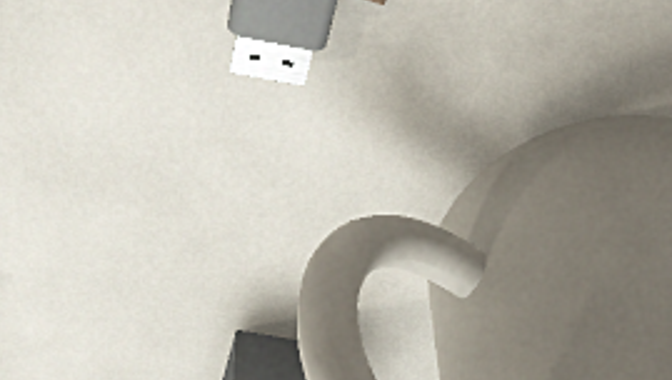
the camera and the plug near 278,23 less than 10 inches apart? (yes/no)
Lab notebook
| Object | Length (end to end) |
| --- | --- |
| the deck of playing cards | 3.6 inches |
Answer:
yes
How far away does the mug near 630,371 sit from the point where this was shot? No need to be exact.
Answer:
7 inches
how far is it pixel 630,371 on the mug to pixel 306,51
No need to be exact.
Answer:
3 inches
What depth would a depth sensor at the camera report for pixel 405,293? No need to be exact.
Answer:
11 inches
